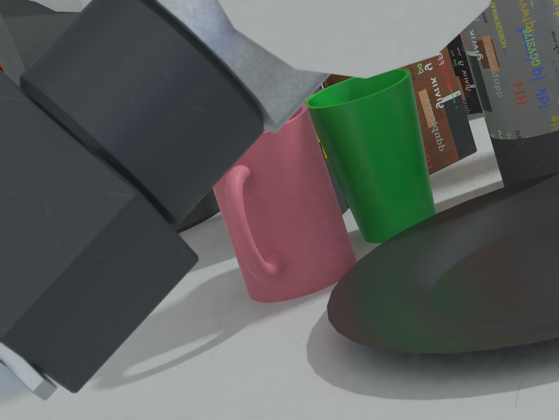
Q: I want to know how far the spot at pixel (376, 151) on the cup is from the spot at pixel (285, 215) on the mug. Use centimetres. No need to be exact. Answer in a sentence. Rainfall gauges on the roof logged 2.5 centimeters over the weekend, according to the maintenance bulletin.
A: It's about 8 centimeters.
